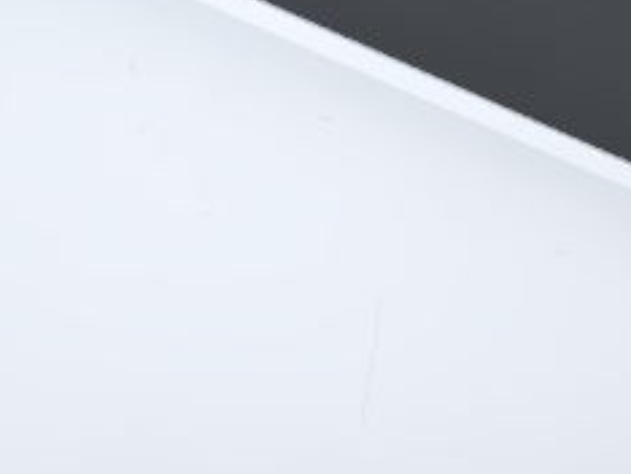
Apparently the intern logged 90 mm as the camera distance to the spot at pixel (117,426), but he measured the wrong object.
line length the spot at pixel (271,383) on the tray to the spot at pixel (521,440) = 37 mm
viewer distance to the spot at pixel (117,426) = 131 mm
